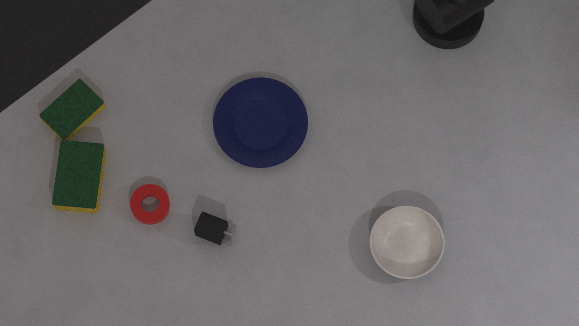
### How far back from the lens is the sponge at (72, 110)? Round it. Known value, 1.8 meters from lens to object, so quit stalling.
1.8 meters

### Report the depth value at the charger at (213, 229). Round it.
~1.7 meters

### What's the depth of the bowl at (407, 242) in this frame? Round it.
~1.8 meters

